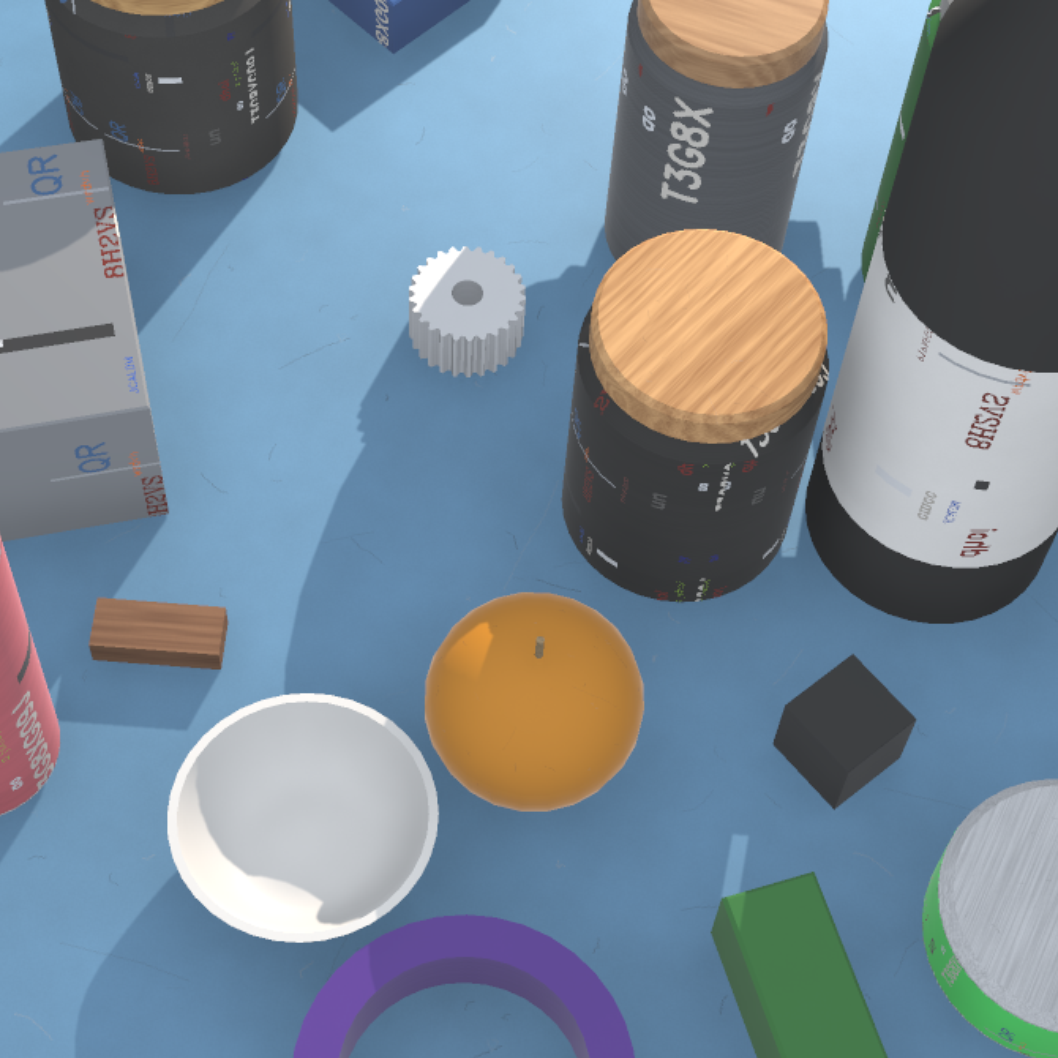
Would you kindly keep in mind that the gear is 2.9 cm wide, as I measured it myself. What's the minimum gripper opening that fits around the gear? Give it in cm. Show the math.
Real span ≈ 2.9 cm (your figure)
So the width is 2.9 cm.
